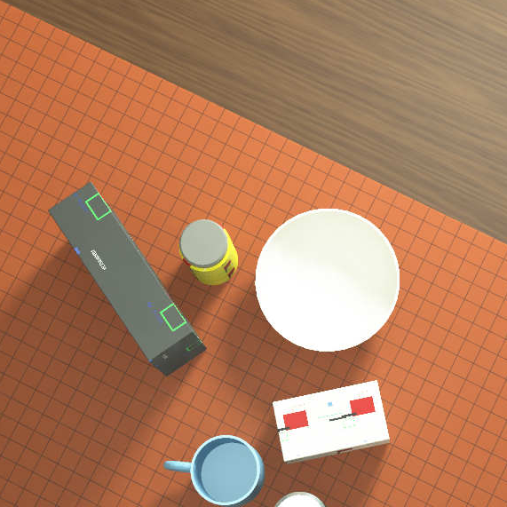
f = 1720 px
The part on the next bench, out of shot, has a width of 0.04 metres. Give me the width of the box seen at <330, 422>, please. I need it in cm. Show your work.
Depth ≈ 200.8 cm
Edges: (324, 392), (337, 453)
Size in pixels = √((337 − 324)² + (453 − 392)²) = 62 px
True size = depth × size in pixels ÷ focal length = 200.8 × 62 ÷ 1720 = 7.2 cm
